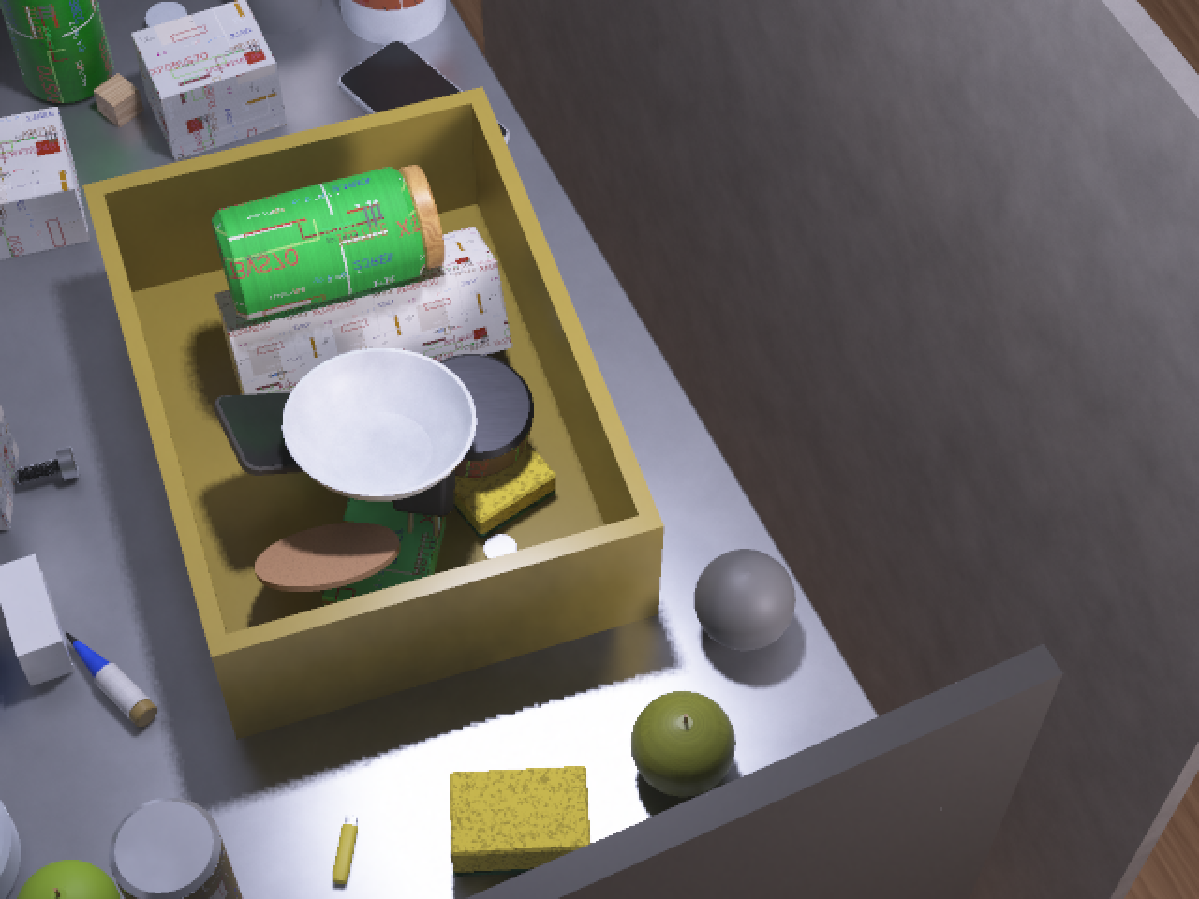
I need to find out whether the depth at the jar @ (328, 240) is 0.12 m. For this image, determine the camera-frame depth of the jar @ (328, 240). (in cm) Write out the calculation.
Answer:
Real size ~ 15.2 cm
Edge pixels: (223, 268), (436, 211)
Size in the image = sqrt((436 - 223)**2 + (268 - 211)**2) = 220 px
Focal length ~ 2170 px
Distance = focal length * real size / size in the image = 2170 * 15.2 / 220 = 149.9 cm
